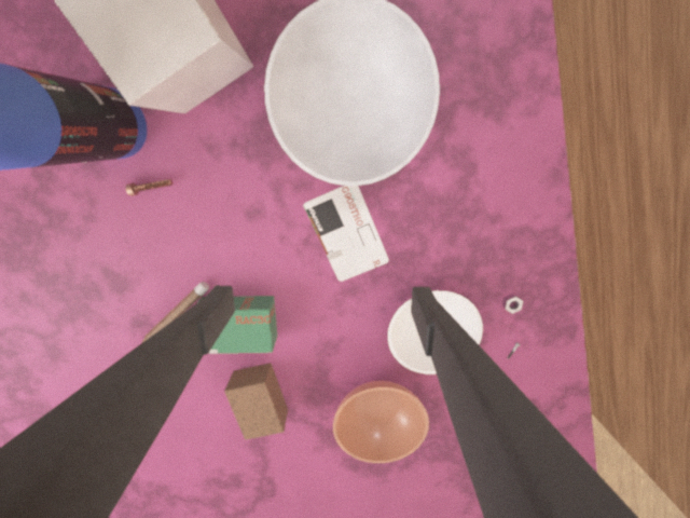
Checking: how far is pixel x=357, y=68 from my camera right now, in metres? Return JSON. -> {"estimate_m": 0.288}
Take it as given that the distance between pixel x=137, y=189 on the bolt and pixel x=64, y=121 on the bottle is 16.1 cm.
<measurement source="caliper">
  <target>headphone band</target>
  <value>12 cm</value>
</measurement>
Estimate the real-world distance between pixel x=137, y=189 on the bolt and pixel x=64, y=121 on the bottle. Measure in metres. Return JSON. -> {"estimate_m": 0.161}
